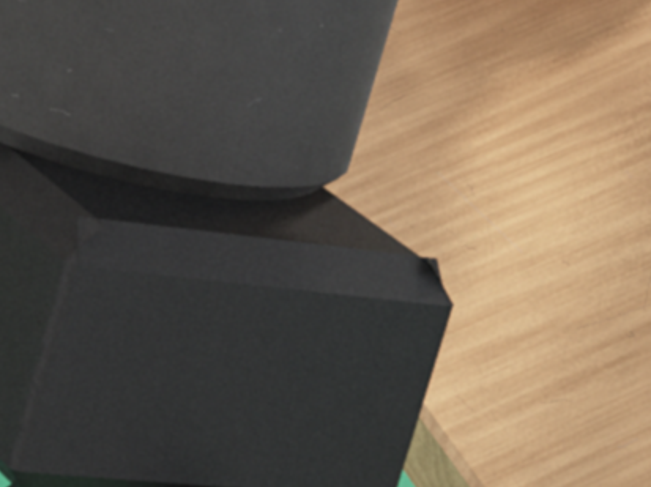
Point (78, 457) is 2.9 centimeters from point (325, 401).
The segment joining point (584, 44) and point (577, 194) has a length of 3.9 centimeters.
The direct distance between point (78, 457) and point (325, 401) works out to 2.9 centimeters.
